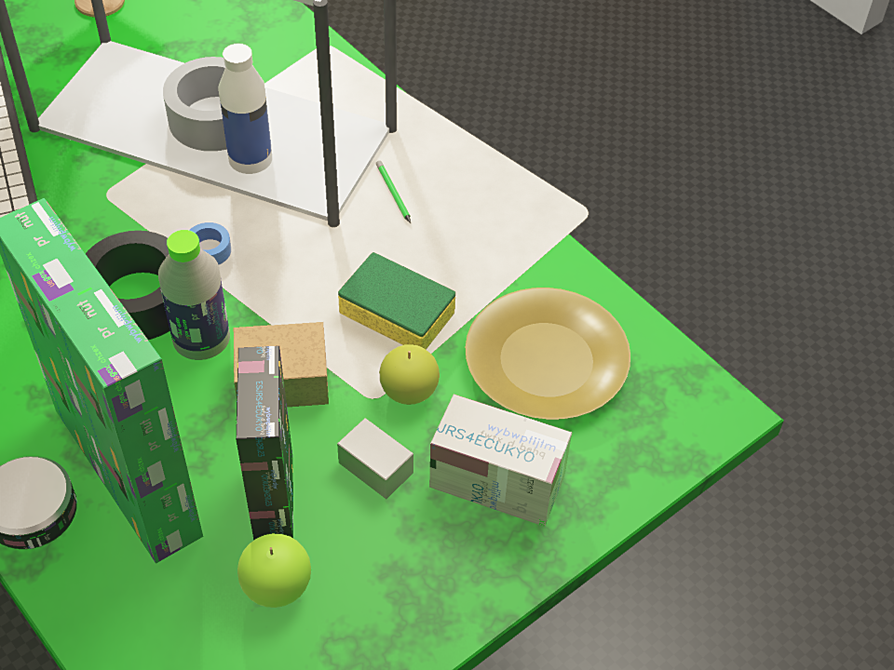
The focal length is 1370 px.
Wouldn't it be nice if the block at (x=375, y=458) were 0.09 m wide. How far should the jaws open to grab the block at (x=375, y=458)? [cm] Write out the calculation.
Distance ≈ 130.7 cm
Edges: (346, 436), (405, 480)
Size in pixels = √((405 - 346)² + (480 - 436)²) = 74 px
Actual size = distance · size in pixels / focal length = 130.7 · 74 / 1370 = 7.1 cm
